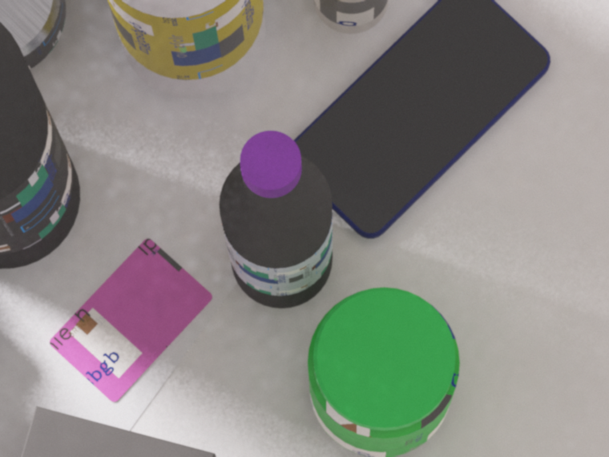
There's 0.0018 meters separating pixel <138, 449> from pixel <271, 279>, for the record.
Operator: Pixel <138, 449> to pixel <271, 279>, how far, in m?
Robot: 0.0018 meters can't be right. It looks like about 0.118 meters.
